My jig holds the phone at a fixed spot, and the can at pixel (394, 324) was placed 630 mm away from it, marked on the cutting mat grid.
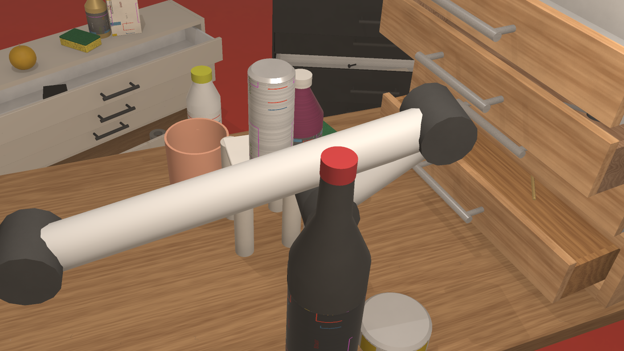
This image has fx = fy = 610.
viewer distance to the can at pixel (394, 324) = 630 mm.
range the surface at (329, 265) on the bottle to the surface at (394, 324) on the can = 186 mm.
